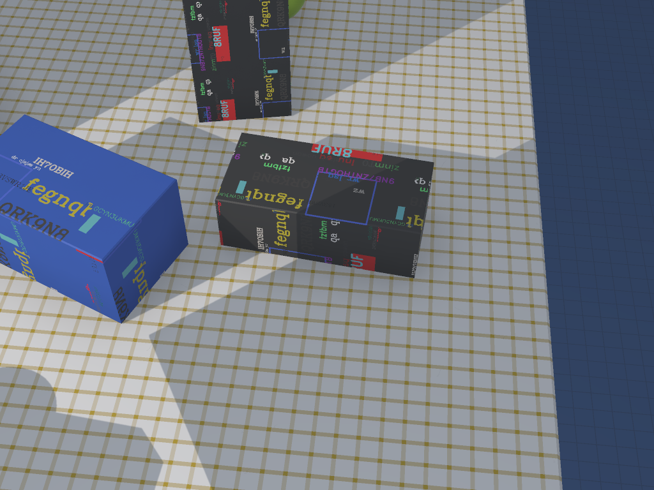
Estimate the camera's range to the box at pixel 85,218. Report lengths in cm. ~52 cm
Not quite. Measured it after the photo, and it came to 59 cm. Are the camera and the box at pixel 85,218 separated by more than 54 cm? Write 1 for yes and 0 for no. 1
